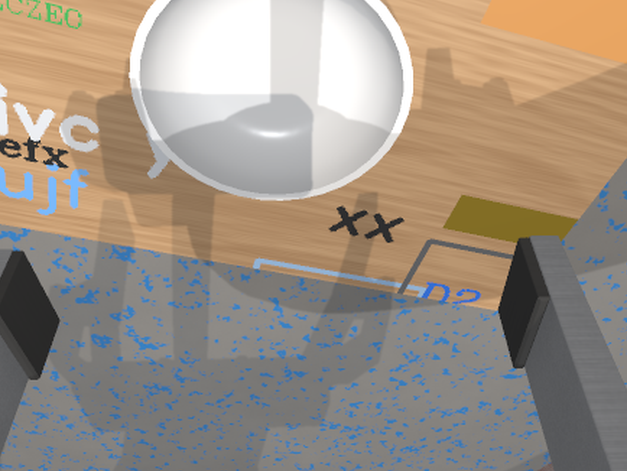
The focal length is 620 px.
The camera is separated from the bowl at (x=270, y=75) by 212 millimeters.
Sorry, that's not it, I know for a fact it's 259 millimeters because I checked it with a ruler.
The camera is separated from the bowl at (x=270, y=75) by 259 millimeters.
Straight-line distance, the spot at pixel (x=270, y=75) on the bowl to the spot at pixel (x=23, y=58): 102 millimeters.
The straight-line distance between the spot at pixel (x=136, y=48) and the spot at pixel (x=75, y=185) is 104 millimeters.
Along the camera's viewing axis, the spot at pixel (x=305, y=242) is 335 millimeters out.
